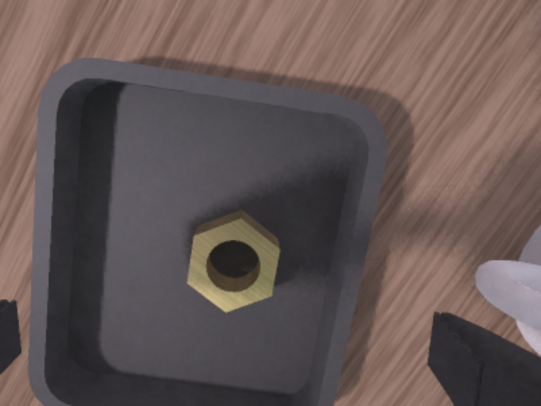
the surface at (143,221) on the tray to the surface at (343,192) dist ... 8cm
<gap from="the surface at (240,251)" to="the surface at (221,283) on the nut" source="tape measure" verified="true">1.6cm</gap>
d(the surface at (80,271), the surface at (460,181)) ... 15.3cm
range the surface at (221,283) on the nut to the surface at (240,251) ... 1.6cm
